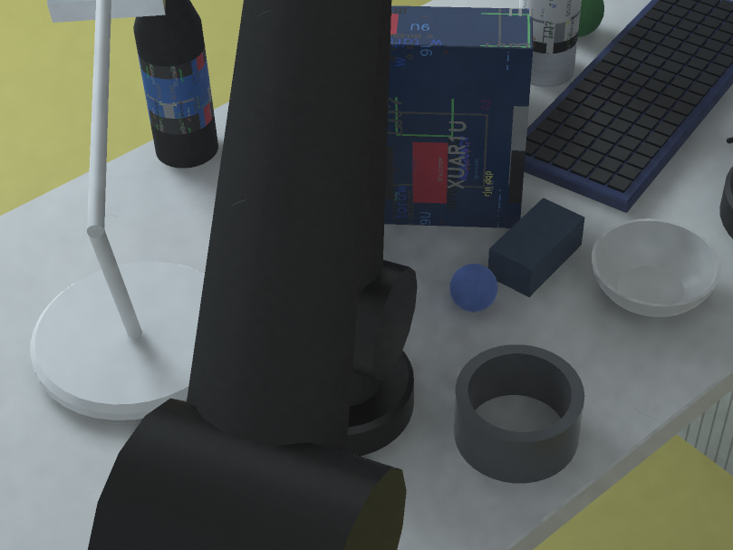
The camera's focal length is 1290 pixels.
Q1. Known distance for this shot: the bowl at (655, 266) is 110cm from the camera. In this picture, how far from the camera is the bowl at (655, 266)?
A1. 110cm

